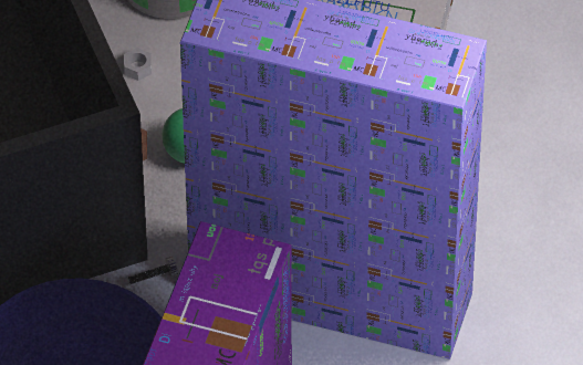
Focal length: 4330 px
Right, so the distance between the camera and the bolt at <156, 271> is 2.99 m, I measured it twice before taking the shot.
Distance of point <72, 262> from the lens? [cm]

298 centimetres

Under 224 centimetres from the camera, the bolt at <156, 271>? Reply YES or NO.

NO

